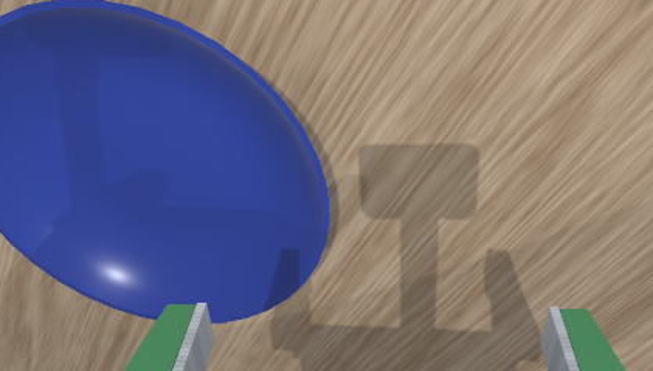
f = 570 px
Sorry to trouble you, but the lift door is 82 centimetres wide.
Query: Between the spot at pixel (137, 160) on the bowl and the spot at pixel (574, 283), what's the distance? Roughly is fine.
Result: Approx. 22 centimetres
